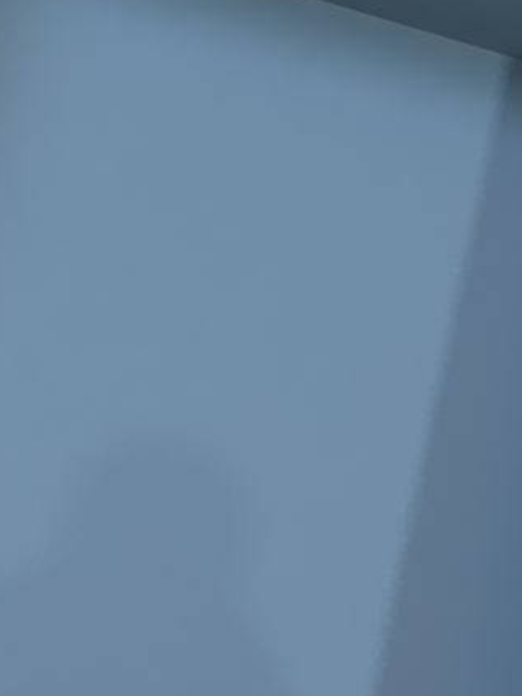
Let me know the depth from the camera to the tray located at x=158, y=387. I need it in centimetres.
About 47.1 centimeters.
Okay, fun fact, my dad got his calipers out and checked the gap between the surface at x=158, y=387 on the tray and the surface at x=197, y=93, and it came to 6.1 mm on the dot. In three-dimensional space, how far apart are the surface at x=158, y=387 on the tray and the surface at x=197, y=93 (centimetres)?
About 6.1 centimeters, going by the photo. Is 6.1 mm a typo?
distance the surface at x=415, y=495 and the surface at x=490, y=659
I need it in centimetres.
About 3.2 centimeters.
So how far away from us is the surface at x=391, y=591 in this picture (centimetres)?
About 46.4 centimeters.
